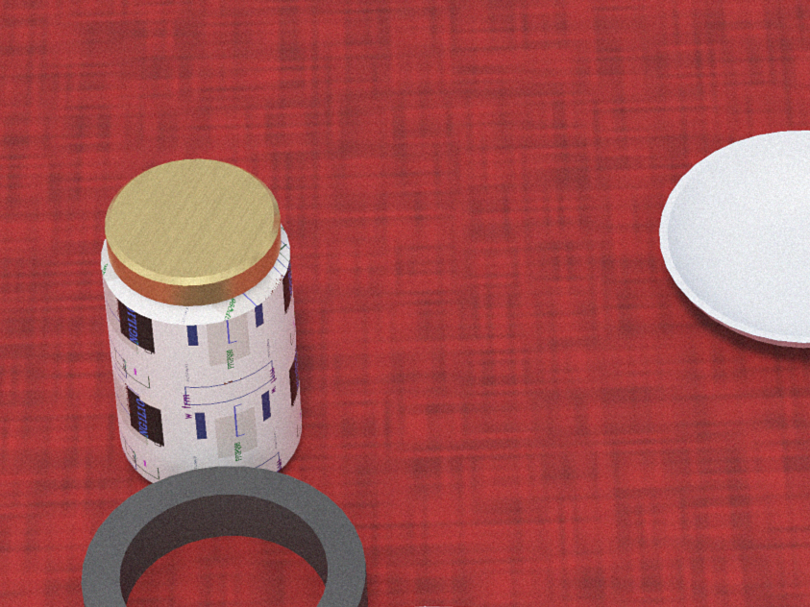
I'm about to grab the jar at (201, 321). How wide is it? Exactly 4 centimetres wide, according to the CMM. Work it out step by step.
Physical span ≈ 4.0 cm (your figure)
No estimate is needed, so the answer is 4.0 cm.
